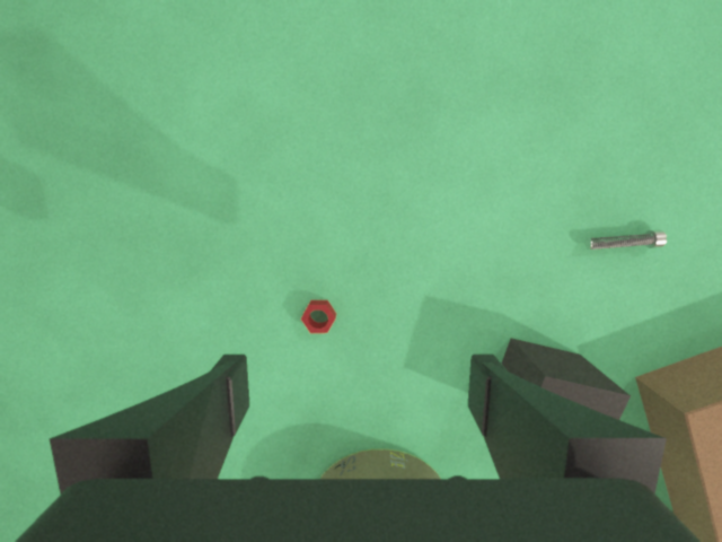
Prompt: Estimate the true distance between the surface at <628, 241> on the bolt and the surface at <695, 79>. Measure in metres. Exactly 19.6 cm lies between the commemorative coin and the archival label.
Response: Around 0.079 meters.

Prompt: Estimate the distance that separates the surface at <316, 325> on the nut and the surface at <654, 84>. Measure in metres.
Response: Around 0.201 meters.

